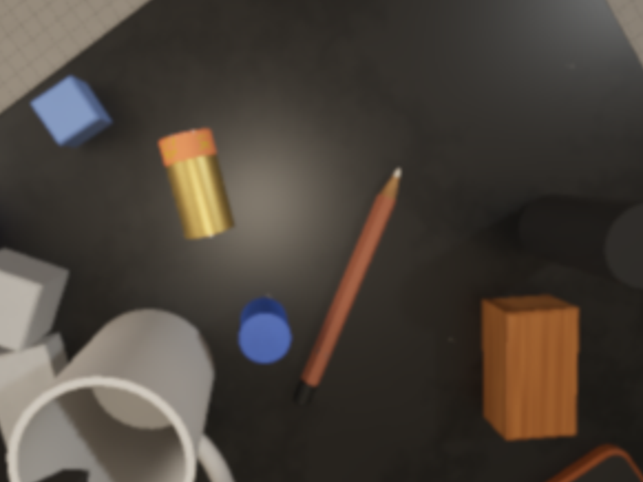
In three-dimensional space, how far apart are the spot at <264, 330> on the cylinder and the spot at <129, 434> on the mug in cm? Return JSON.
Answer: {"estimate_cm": 9.8}
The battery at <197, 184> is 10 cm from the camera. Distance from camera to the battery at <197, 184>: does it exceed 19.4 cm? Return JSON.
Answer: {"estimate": false}
